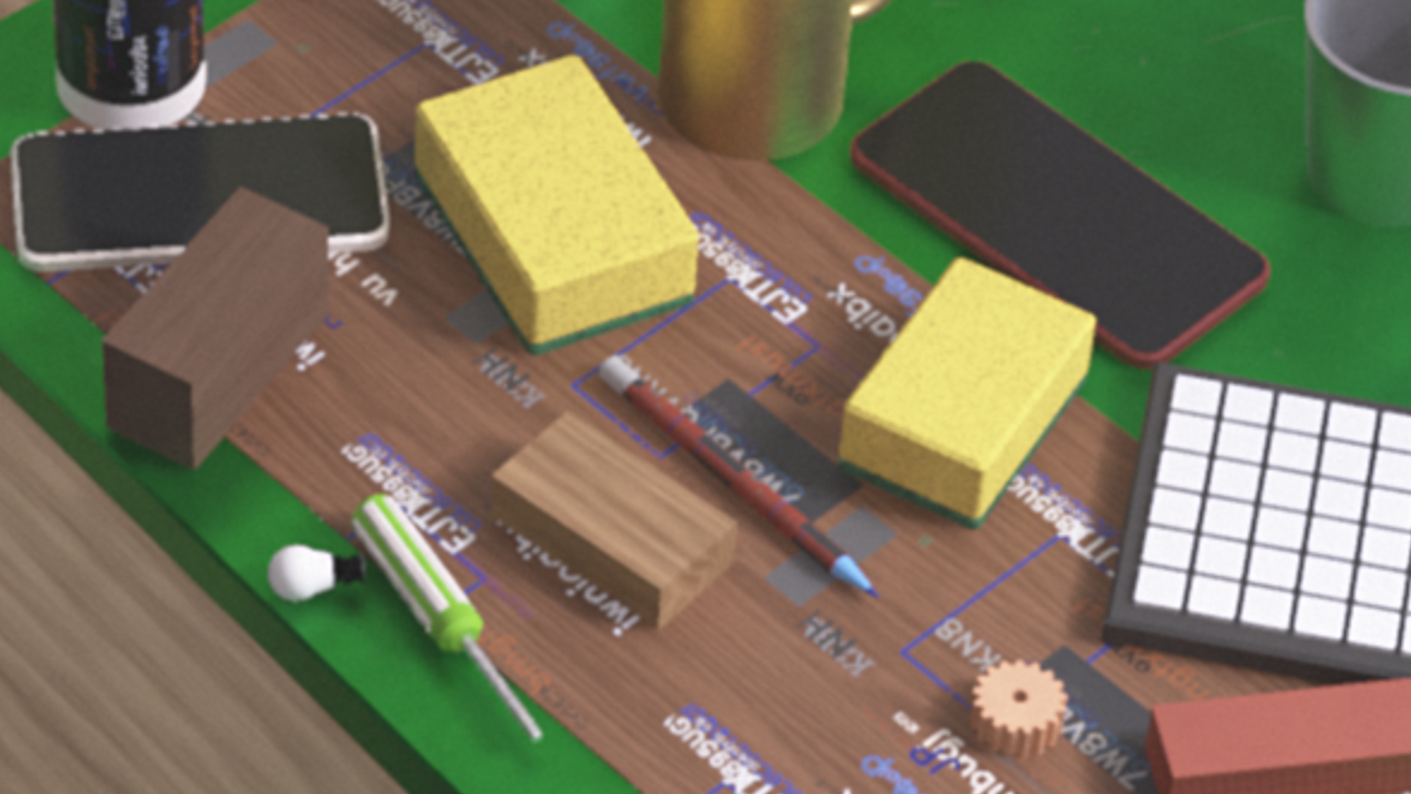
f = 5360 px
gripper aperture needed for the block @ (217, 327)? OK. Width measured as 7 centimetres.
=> 7 centimetres
